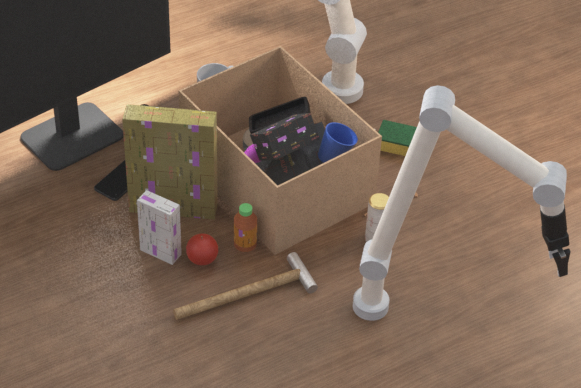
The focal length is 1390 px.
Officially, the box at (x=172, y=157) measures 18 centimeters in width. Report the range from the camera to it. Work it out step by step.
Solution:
Real size: about 18.0 cm (given)
Edges: (125, 161), (216, 161)
Size in the image = 216 - 125 = 91 px
Distance from the camera = focal length * real size / size in the image = 1390 * 18.0 / 91 = 274.9 cm
